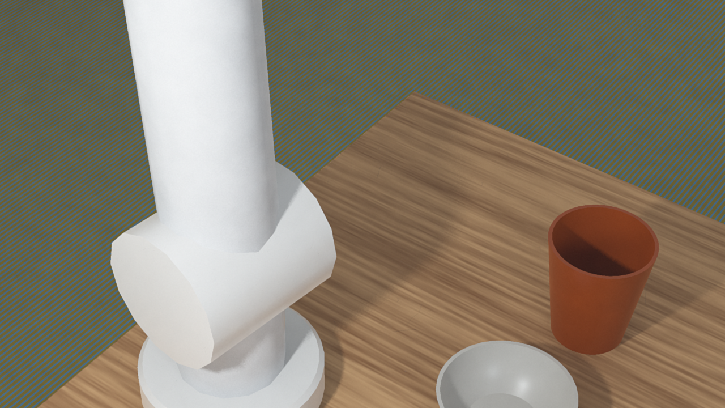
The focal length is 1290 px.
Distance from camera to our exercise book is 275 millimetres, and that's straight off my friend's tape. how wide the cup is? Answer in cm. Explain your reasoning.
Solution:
Depth ≈ 98.9 cm
Edges: (549, 279), (647, 279)
Apparent size = 647 - 549 = 98 px
Physical size = depth · apparent size / focal length = 98.9 · 98 / 1290 = 7.5 cm
